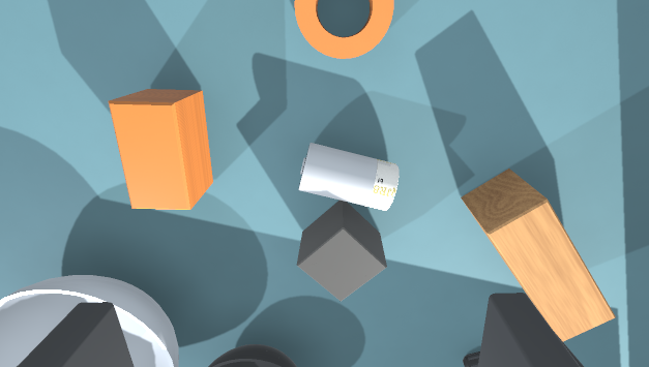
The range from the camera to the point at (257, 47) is 0.215m.
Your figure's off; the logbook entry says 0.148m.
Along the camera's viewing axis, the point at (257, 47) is 0.148m out.
